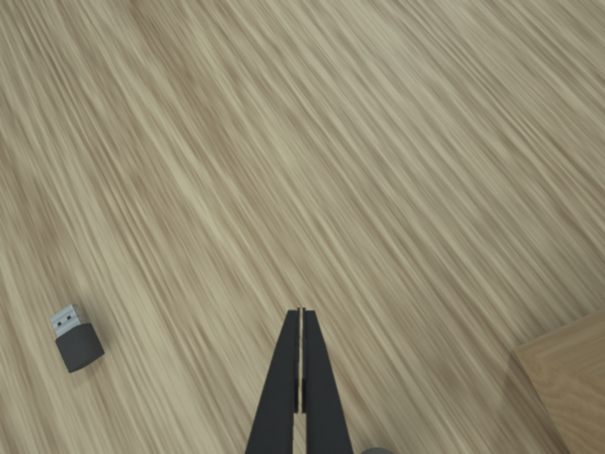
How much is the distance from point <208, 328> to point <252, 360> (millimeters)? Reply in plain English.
Close to 27 mm.
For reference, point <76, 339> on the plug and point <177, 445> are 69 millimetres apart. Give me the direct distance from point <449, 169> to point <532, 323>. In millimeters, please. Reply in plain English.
I get 84 mm.
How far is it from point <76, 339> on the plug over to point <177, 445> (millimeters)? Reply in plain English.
Based on your figure, 69 mm.
